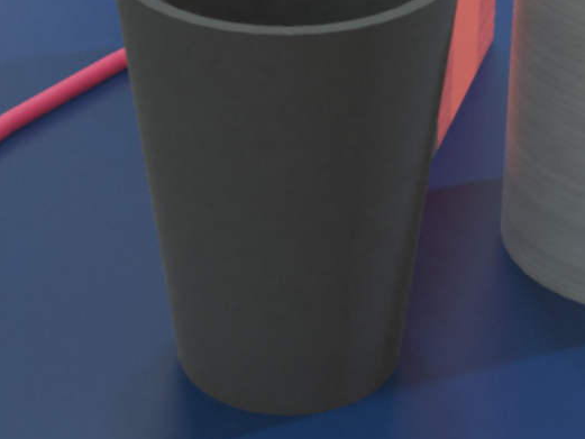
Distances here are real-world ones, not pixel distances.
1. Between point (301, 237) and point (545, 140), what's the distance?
approximately 3 inches
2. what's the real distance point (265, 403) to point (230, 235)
approximately 1.7 inches
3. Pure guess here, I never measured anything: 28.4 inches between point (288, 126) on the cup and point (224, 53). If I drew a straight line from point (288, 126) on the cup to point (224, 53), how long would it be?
approximately 0.7 inches
